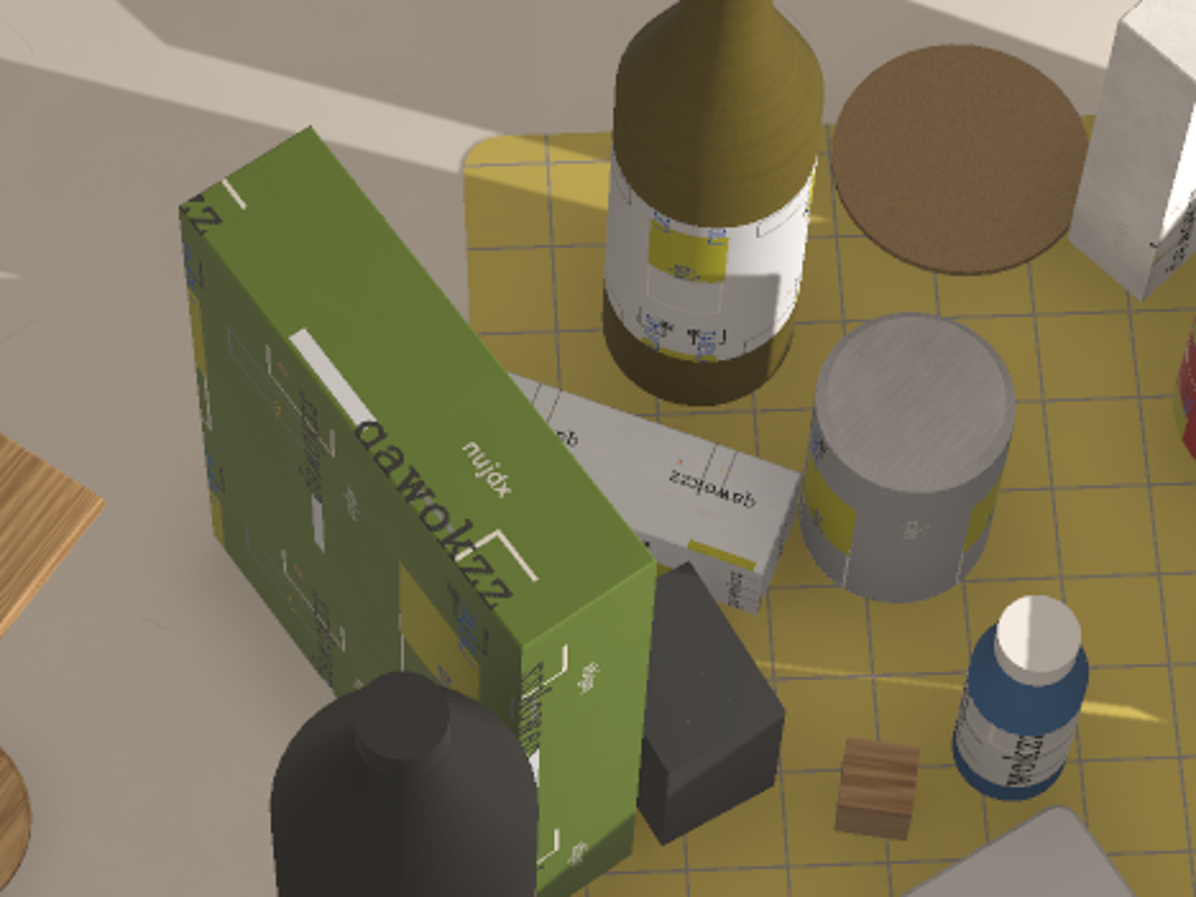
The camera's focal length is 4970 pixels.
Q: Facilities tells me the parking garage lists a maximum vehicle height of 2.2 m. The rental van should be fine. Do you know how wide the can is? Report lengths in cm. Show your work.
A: Depth ≈ 183.2 cm
Opposite edges: (808, 443), (1002, 471)
Apparent size = √((1002 - 808)² + (471 - 443)²) = 196 px
Actual size = depth × apparent size / focal length = 183.2 × 196 / 4970 = 7.2 cm
